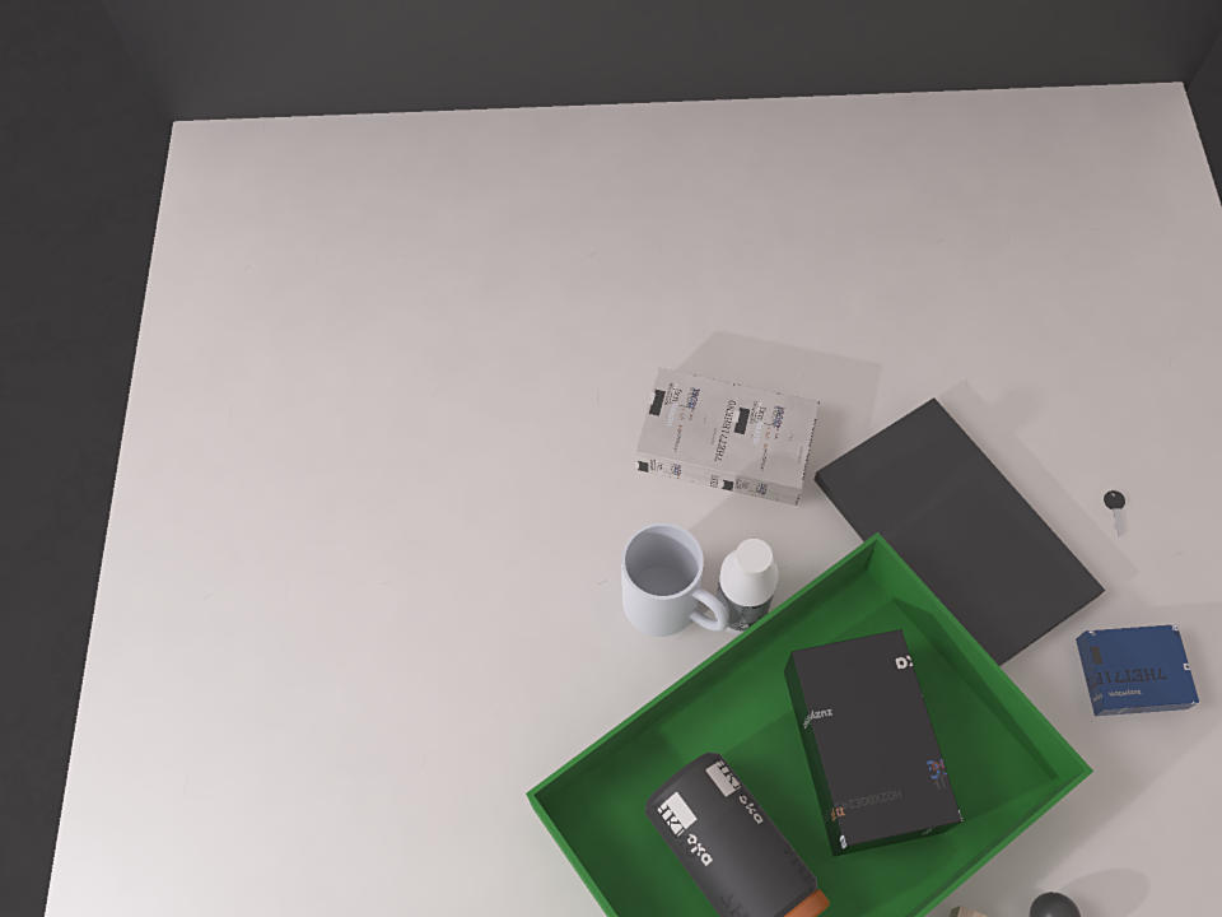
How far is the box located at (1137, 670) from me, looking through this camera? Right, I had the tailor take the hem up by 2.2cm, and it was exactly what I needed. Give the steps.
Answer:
Real size ≈ 9.0 cm
Edges: (1085, 674), (1189, 666)
Size in pixels = √((1189 − 1085)² + (674 − 666)²) = 104 px
Focal length ≈ 1190 px
Depth = focal length × real size / size in pixels = 1190 × 9.0 / 104 = 103.0 cm
